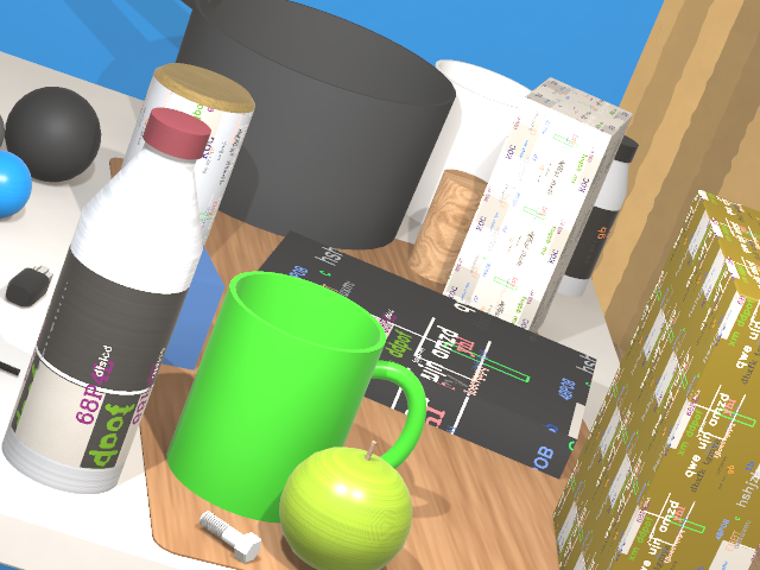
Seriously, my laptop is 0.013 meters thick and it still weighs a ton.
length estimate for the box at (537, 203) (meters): 0.165
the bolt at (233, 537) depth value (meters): 1.057
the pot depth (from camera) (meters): 1.474
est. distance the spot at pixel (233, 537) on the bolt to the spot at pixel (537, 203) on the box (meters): 0.446
